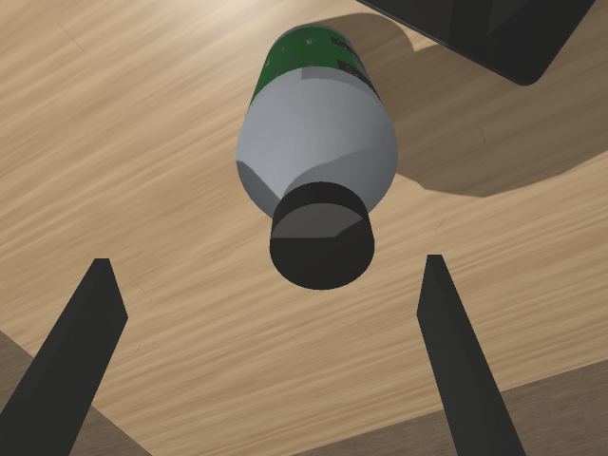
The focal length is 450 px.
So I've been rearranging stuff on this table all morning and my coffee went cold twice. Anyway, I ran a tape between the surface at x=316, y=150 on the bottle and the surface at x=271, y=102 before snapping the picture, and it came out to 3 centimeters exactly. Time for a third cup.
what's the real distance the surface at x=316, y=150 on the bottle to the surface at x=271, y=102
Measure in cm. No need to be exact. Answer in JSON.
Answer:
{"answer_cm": 3}
